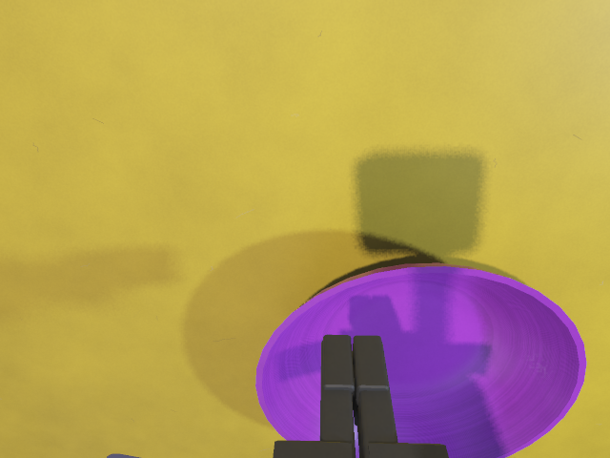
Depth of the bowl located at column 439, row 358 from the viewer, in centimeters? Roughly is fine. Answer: That's 23cm.
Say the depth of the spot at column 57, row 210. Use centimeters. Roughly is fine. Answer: About 19cm.
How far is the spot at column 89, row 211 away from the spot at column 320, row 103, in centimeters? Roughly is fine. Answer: Straight line: 12cm.
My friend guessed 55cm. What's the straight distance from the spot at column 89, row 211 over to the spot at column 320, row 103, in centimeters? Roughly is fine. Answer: Around 12cm.
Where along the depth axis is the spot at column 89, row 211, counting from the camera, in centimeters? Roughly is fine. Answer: That's 19cm.
